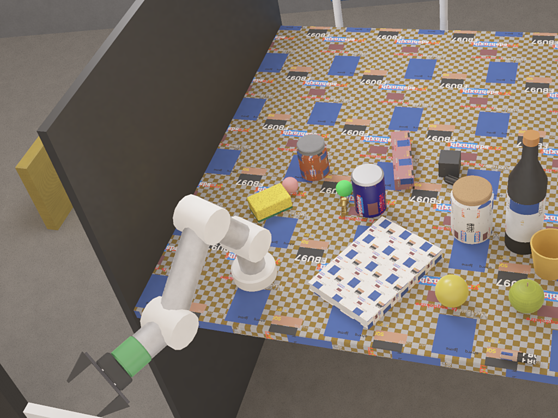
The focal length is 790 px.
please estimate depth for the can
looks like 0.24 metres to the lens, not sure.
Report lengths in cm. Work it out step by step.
Real size ≈ 7.1 cm
Edges: (353, 192), (384, 189)
Apparent size = √((384 − 353)² + (192 − 189)²) = 31 px
Depth = focal length × real size ÷ apparent size = 790 × 7.1 ÷ 31 = 180.9 cm
